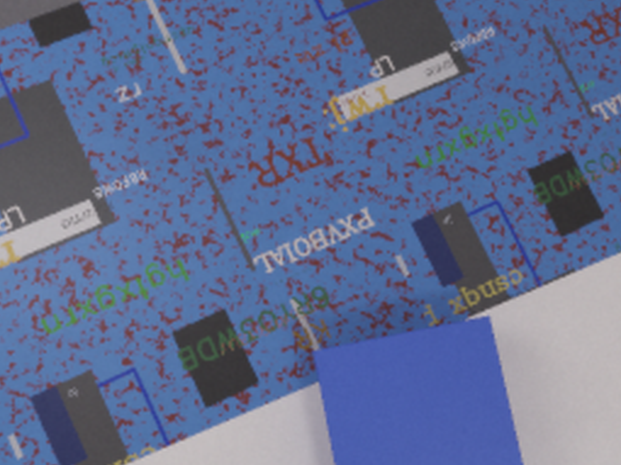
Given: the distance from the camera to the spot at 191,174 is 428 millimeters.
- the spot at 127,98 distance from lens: 443 millimeters
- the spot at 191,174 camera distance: 428 millimeters
